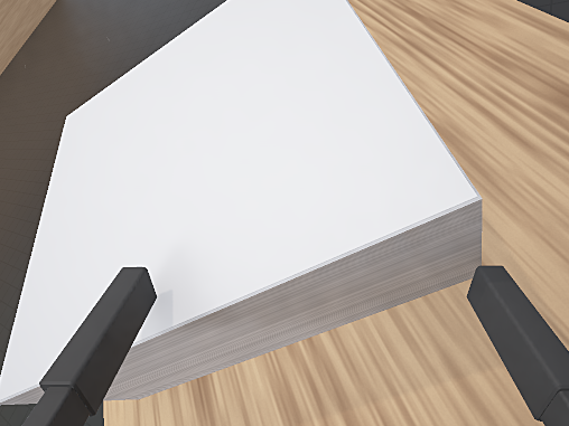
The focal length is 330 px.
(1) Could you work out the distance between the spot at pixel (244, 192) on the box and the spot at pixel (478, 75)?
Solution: 155 mm
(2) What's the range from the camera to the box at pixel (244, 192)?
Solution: 123 mm
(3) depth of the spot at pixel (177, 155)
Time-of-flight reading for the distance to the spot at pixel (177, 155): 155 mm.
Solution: 155 mm
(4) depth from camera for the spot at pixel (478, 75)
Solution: 181 mm
